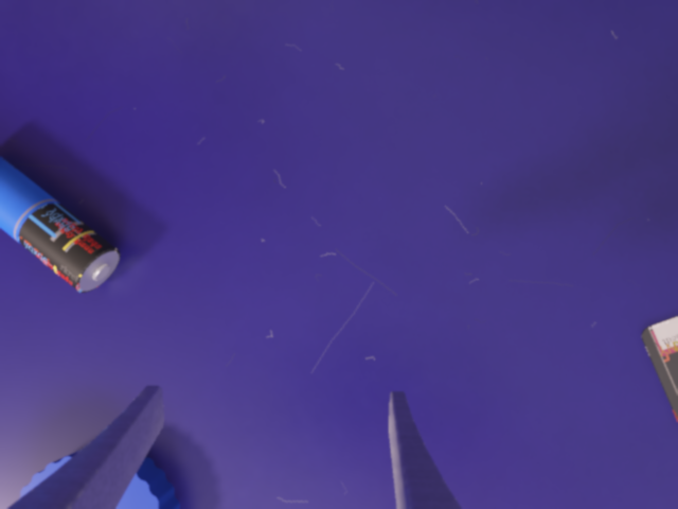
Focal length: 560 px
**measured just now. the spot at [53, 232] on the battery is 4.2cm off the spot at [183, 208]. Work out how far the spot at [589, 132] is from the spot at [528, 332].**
7cm

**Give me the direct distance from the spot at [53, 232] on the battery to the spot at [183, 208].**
4.2cm

